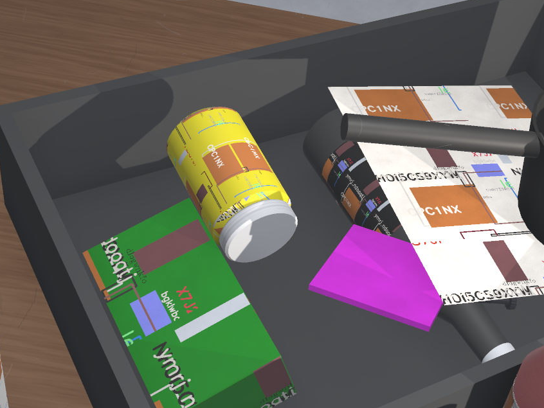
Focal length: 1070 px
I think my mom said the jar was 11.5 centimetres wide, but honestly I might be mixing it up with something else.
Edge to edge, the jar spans 6.8 centimetres.
